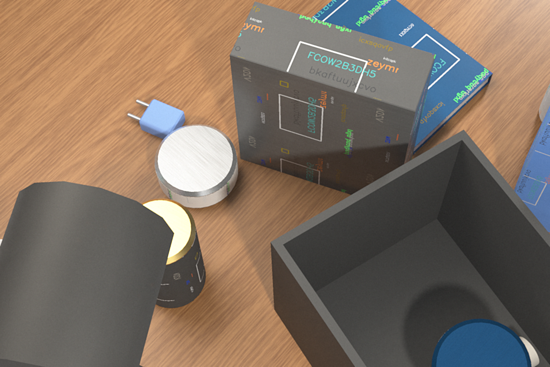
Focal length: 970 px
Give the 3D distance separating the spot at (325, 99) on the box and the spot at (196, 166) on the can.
Around 18.9 cm.
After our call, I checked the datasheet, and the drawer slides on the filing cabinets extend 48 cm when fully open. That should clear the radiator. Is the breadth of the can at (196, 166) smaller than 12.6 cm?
Yes
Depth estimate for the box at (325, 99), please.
86.5 cm, roughly.
